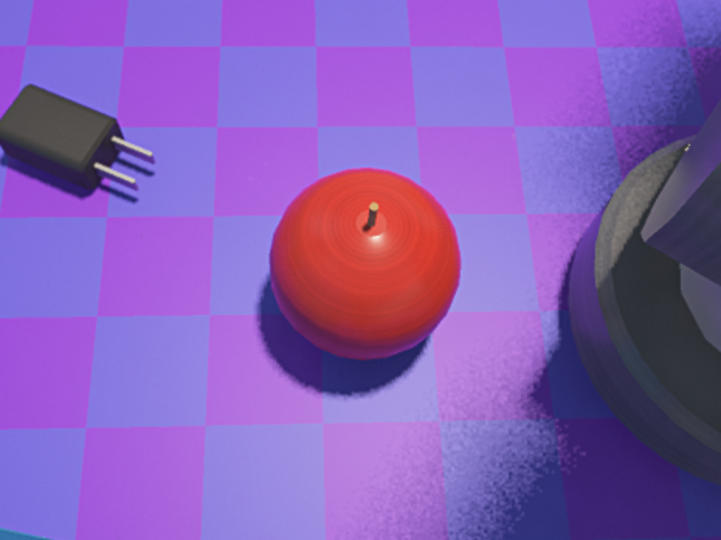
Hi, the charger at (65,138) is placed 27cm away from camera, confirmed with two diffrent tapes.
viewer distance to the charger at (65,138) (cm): 27
